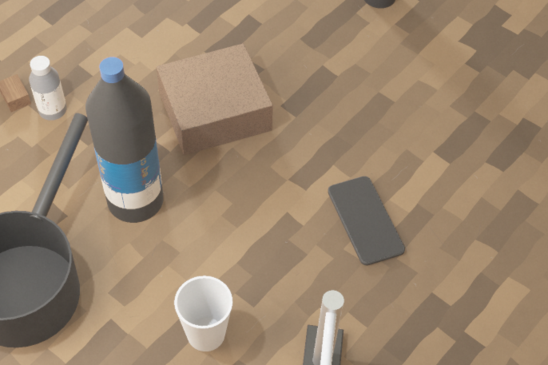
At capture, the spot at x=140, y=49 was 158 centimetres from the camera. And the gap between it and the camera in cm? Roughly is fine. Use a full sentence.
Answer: The camera depth at the spot at x=140, y=49 is 158 centimetres.
